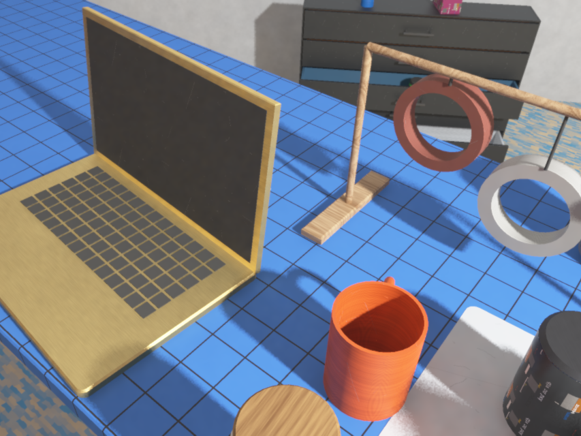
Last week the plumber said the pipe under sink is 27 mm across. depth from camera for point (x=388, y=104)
2180 mm.
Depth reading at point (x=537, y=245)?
585 mm.
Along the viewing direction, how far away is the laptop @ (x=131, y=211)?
694 mm.
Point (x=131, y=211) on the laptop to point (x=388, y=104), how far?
1650 mm.
